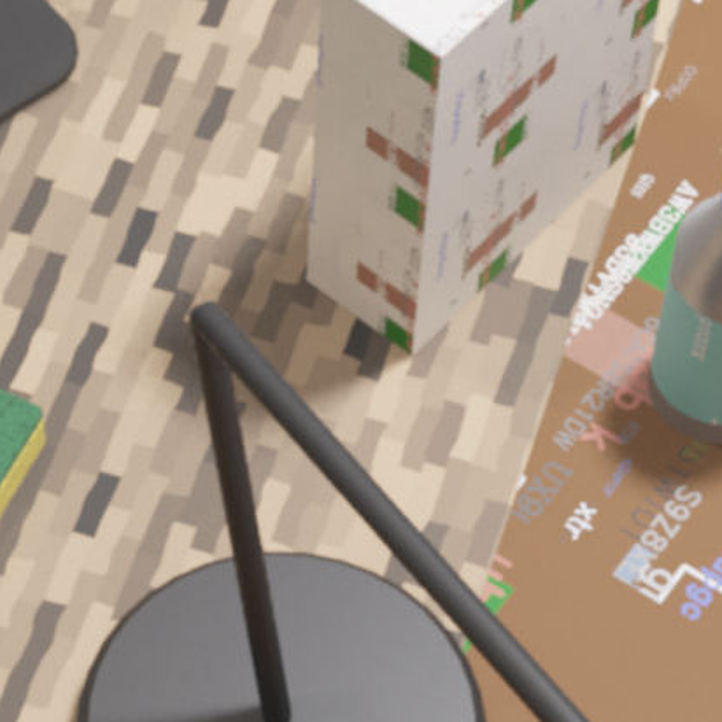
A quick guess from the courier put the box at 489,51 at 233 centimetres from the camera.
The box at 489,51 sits 130 centimetres from the camera.
